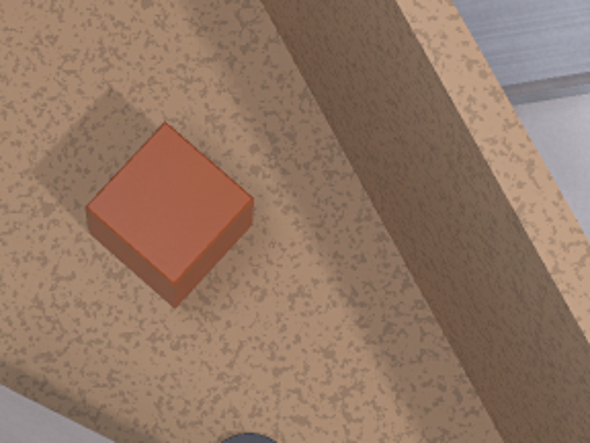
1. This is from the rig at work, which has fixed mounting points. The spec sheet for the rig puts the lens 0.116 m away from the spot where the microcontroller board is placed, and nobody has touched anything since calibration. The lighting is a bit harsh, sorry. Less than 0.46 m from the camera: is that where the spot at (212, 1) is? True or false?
False.
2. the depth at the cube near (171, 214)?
~0.539 m.
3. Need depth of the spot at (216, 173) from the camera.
~0.541 m.
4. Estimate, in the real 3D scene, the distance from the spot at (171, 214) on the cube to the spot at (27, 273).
~0.039 m.
